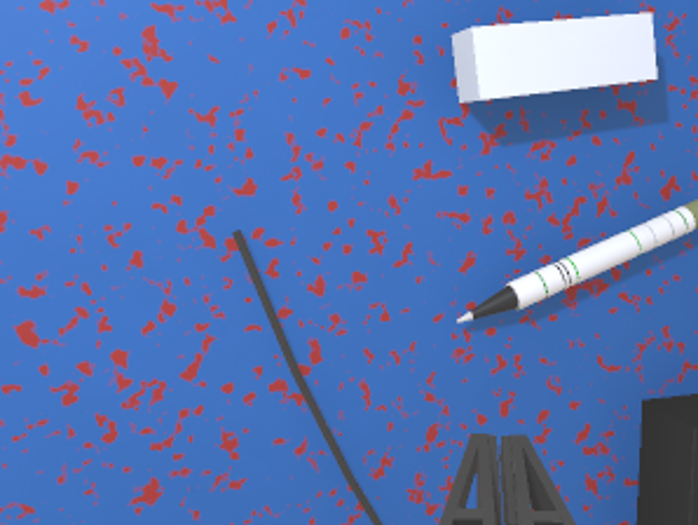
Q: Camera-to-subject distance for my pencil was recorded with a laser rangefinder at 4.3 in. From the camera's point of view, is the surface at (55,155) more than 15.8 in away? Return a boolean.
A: False
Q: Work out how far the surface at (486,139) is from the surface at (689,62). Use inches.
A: 4.7
